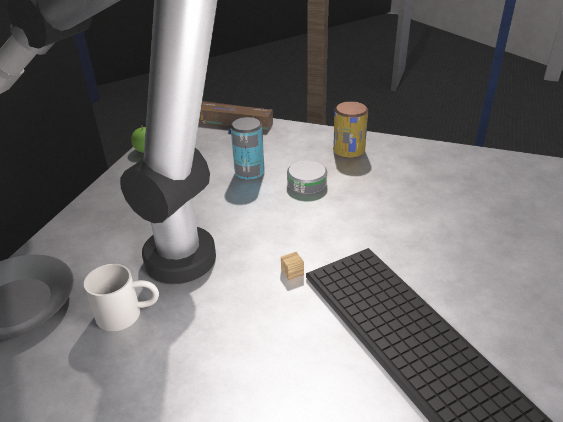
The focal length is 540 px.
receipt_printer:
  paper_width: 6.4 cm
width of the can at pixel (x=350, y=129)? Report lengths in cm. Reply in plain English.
I'd estimate 7.2 cm.
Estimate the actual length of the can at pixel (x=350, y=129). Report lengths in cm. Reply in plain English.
Around 12.5 cm, longest side.
